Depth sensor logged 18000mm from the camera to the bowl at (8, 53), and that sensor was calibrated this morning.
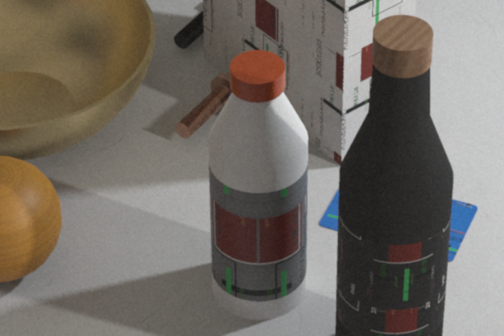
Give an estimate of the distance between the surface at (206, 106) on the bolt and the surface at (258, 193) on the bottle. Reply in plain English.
Just about 197mm.
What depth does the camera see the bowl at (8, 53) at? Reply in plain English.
That 18000mm doesn't fit this picture. I'd estimate 1318mm.
